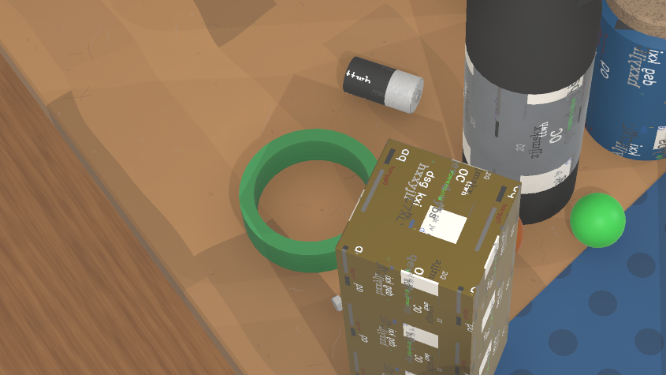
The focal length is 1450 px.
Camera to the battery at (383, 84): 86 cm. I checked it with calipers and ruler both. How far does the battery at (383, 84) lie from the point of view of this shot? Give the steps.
Depth = 86.0 cm (as stated)
No estimate is needed, so the answer is 86.0 cm.
